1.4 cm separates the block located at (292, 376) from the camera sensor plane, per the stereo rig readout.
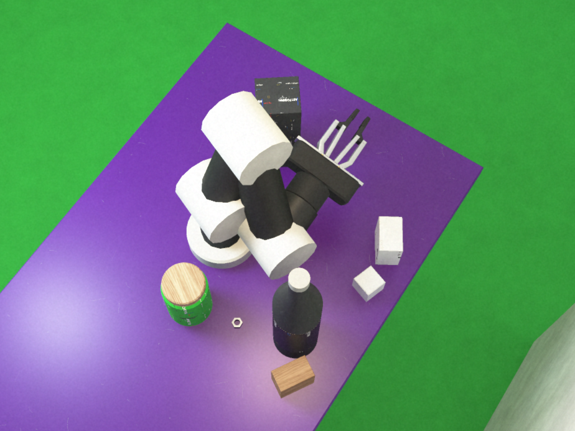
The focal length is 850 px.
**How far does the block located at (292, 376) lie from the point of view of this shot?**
Roughly 1.37m. The 1.4 cm figure must have the wrong number or unit.

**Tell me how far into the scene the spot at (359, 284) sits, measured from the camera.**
Approximately 1.45m.

